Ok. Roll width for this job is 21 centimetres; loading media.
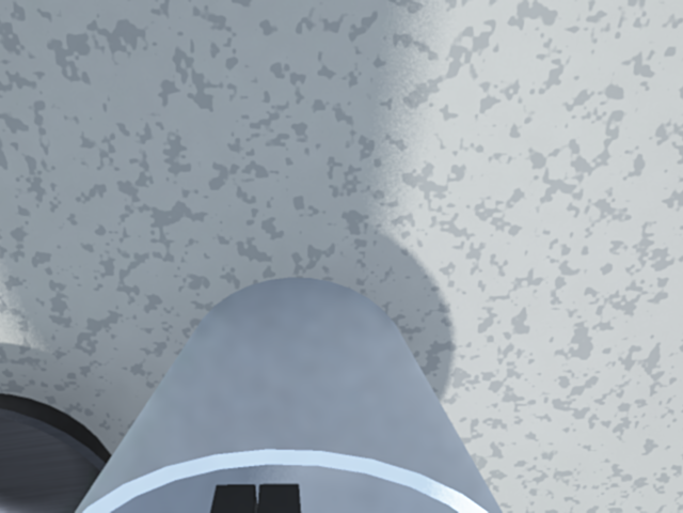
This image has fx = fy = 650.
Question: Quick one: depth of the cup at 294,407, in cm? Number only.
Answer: 10.8

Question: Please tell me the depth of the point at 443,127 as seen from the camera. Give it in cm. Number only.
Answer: 15.4

